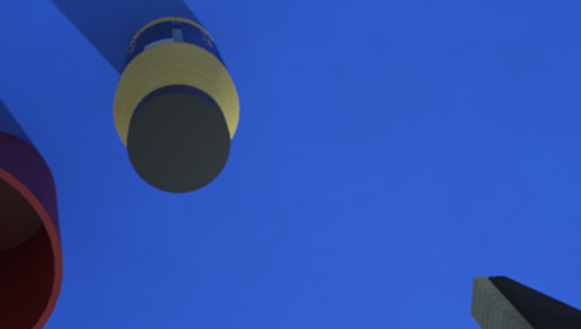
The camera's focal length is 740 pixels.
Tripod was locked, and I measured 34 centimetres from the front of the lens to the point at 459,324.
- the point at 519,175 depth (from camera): 32 centimetres
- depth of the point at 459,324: 34 centimetres
